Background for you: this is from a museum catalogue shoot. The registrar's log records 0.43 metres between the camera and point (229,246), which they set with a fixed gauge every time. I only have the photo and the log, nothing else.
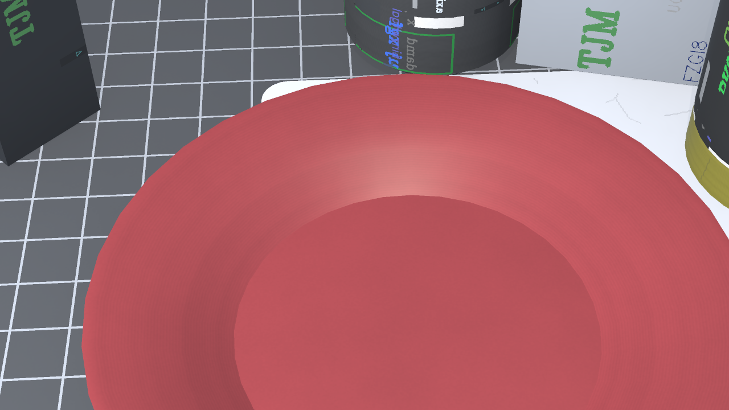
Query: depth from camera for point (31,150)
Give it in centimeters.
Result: 47.4 cm
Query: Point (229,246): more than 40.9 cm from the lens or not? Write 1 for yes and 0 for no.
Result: 1
